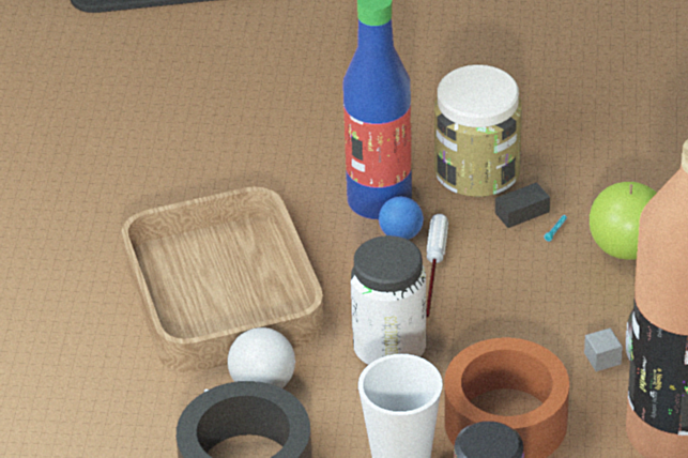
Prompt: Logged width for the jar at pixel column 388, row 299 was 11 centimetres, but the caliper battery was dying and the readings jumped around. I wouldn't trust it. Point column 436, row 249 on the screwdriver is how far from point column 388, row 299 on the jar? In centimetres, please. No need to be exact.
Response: 16 centimetres

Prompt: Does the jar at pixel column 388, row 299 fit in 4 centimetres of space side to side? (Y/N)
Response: N

